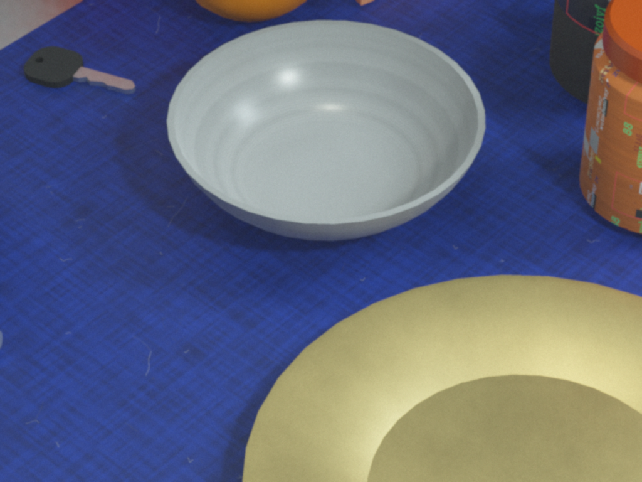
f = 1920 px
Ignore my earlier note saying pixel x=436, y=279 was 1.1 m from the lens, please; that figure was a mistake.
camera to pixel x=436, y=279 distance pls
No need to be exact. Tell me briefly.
Relative to the camera, pixel x=436, y=279 sits at a depth of 0.8 m.
